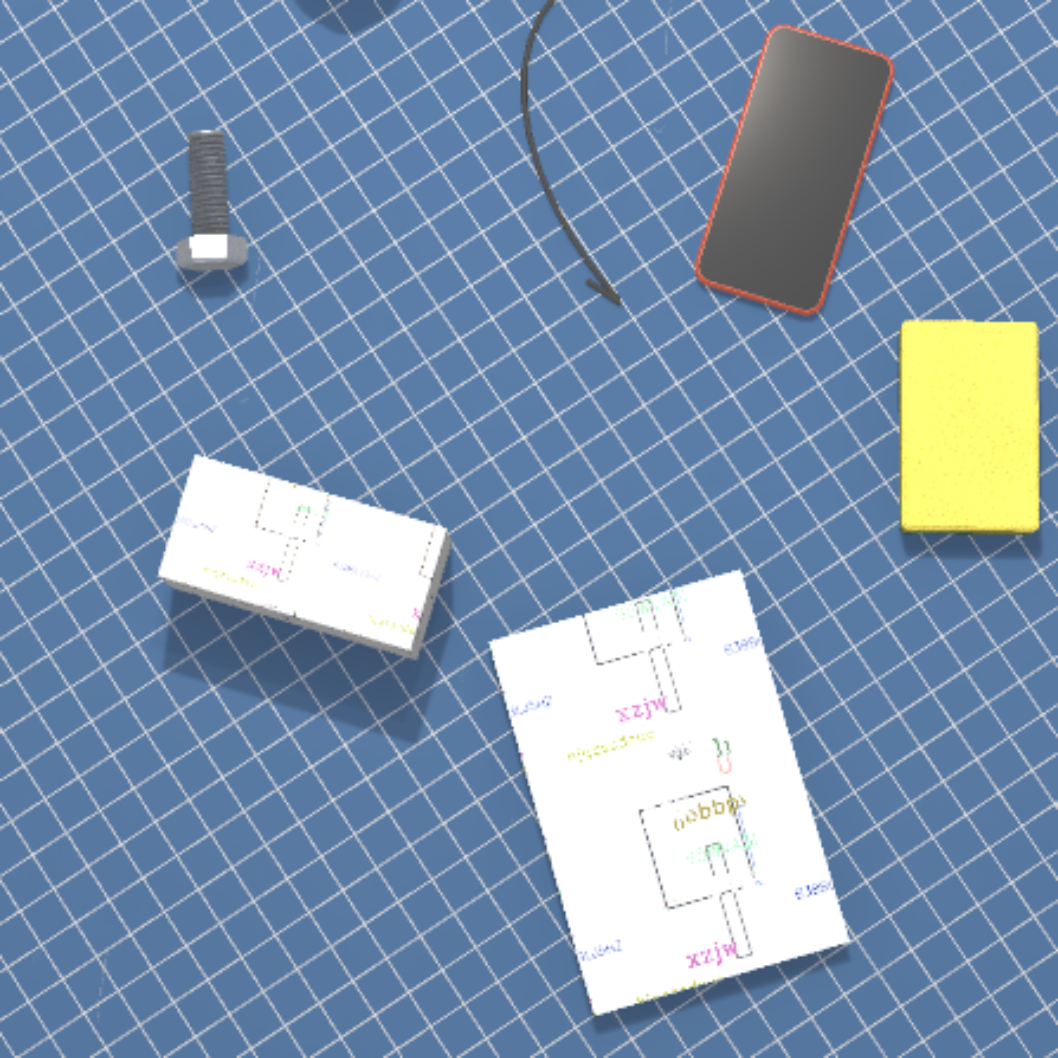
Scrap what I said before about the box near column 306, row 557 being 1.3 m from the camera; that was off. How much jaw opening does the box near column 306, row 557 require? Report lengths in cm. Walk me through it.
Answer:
Distance from the camera ≈ 205.6 cm
Opposite edges: (286, 621), (324, 492)
Apparent size = sqrt((324 - 286)^2 + (621 - 492)^2) = 134 px
Focal length ≈ 4210 px
True size = distance from the camera * apparent size / focal length = 205.6 * 134 / 4210 = 6.5 cm
